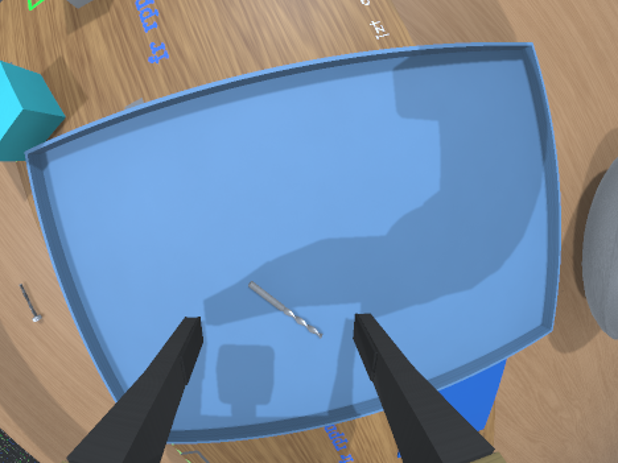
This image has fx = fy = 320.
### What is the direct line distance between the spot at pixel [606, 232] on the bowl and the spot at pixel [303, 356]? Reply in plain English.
They're about 210mm apart.

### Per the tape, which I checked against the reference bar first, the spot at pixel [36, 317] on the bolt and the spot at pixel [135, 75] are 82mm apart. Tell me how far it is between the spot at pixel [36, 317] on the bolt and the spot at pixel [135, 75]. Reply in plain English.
Using the given value, 82mm.

